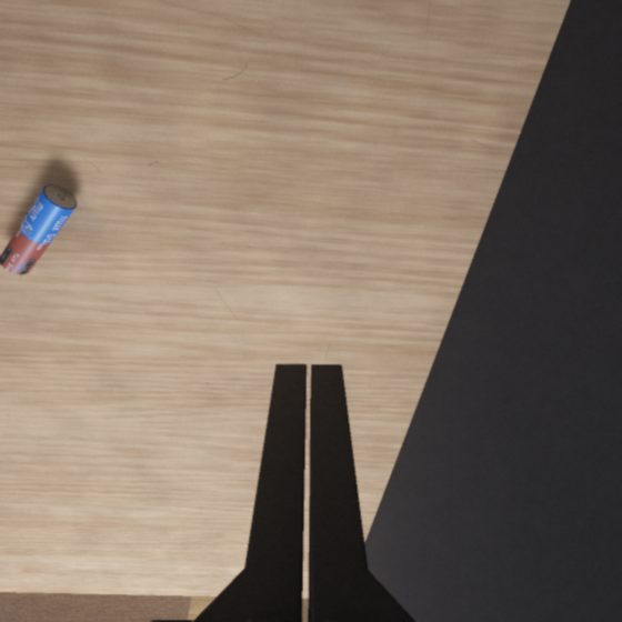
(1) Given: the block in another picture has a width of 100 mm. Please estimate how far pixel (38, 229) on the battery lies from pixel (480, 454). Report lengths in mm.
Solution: 297
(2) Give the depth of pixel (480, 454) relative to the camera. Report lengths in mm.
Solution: 244
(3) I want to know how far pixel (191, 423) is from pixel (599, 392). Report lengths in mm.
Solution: 330
